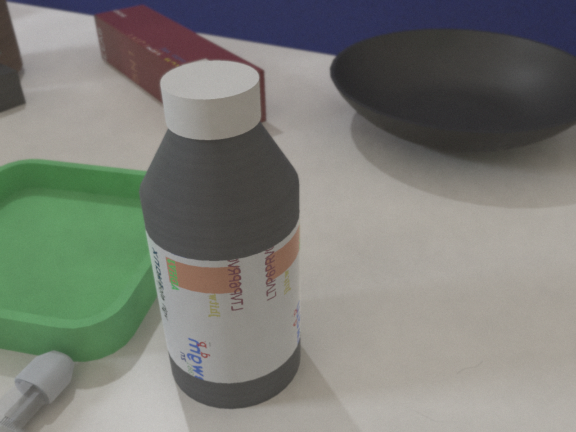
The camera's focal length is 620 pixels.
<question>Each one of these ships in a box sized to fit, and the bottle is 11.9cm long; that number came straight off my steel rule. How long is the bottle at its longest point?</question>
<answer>It's 11.9cm long.</answer>
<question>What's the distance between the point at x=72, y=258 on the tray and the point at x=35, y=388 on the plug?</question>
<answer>It comes to 8.1cm.</answer>
